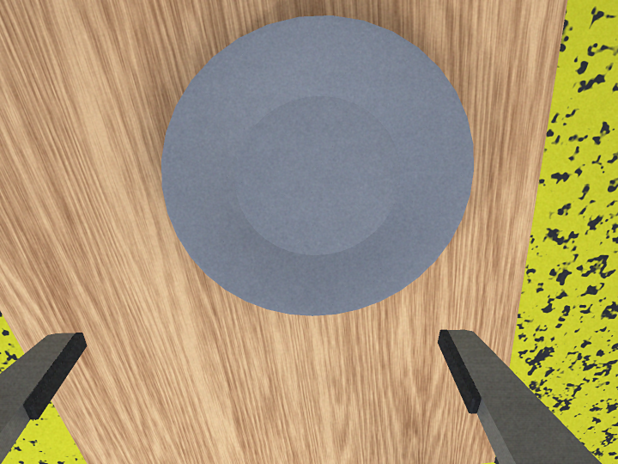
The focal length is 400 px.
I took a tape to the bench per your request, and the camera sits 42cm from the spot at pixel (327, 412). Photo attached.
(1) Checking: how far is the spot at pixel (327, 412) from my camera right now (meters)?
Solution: 0.42 m.
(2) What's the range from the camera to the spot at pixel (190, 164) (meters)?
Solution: 0.277 m.
